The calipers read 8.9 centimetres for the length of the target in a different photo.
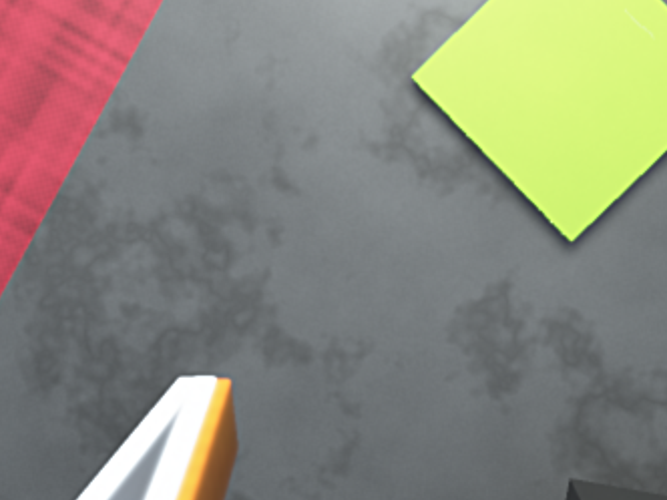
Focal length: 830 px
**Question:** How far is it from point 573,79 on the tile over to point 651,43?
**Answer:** Straight line: 2.6 centimetres.

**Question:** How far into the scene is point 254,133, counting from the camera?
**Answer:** I'd estimate 25.9 centimetres.

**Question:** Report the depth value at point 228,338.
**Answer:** Depth: 26.6 centimetres.

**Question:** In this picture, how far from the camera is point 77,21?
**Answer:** Looks like 26.3 centimetres.

